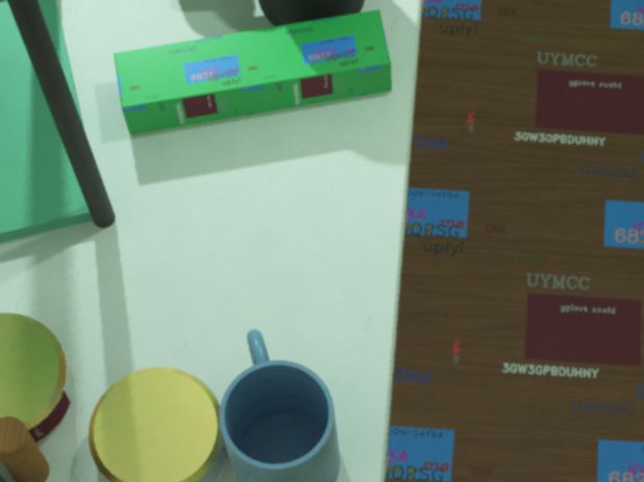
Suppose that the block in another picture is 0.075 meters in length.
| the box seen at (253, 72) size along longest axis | 0.183 meters |
